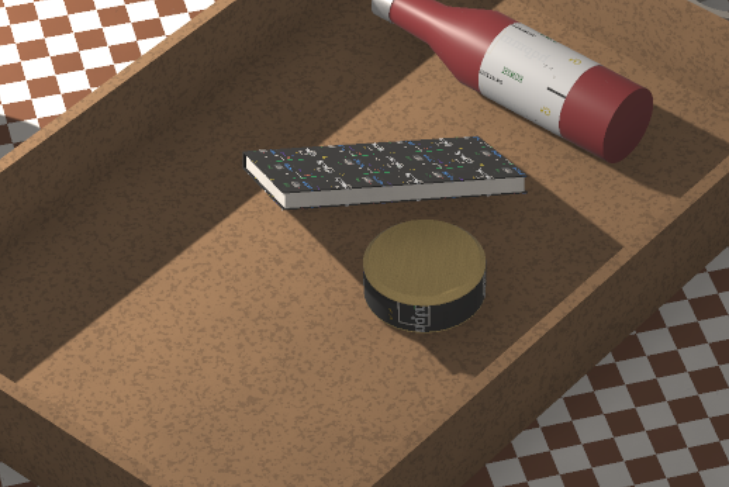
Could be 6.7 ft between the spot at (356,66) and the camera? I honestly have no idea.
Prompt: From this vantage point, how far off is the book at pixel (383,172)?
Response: 7.8 ft

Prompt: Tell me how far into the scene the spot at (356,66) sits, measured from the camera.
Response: 8.4 ft

